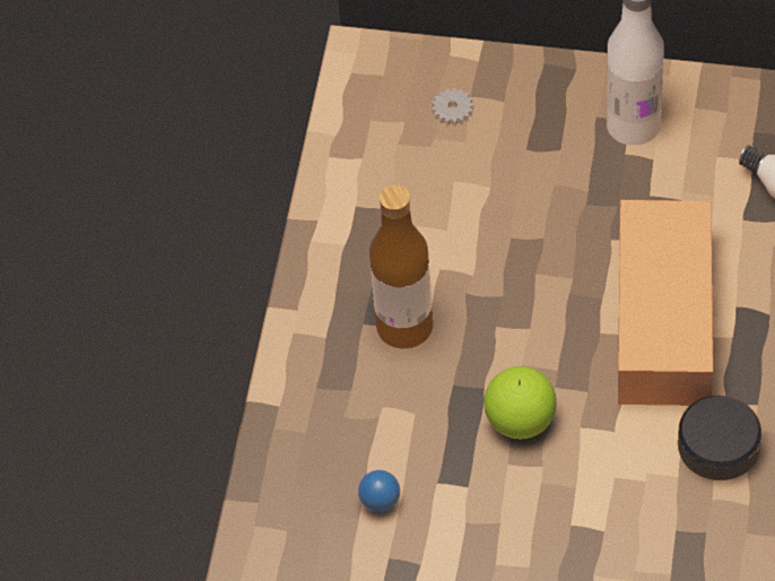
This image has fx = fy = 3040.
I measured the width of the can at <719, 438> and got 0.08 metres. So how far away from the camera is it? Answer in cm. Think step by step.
Real span = 8.0 cm (given)
Opposite edges: (678, 438), (760, 438)
Apparent span = 760 - 678 = 82 px
Depth = focal length * real span / apparent span = 3040 * 8.0 / 82 = 296.6 cm
